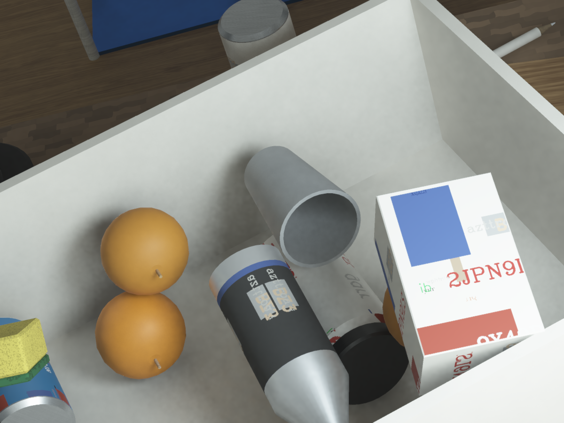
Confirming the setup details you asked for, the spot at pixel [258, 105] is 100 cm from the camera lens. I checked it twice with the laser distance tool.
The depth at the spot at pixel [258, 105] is 100 cm.
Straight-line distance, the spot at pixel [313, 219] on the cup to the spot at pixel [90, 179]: 15 cm.
